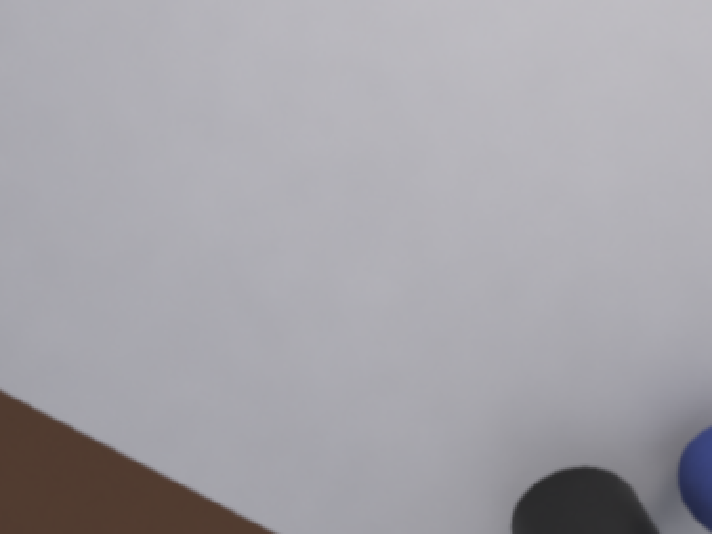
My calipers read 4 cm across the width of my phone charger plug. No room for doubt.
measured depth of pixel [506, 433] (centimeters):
36
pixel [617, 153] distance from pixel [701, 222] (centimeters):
6
